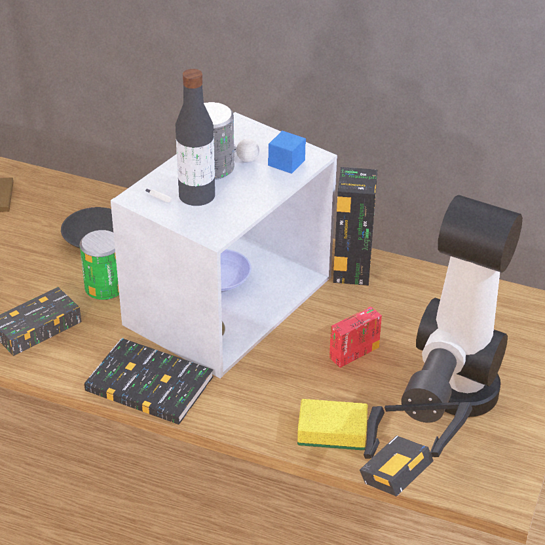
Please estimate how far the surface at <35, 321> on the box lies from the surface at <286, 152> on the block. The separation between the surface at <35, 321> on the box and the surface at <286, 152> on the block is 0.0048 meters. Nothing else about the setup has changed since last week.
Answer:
0.0048 meters can't be right. It looks like about 0.53 meters.
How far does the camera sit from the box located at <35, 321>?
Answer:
The depth is 2.2 meters.
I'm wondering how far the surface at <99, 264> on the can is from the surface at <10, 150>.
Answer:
That's roughly 0.92 meters.
